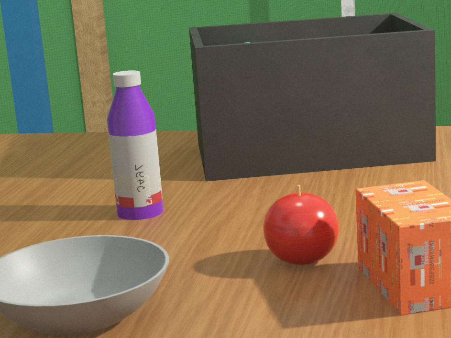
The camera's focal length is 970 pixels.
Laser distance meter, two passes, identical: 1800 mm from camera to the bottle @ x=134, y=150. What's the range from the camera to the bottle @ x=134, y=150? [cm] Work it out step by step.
Distance from the camera = 180.0 cm, as given
No estimate is needed, so the answer is 180.0 cm.
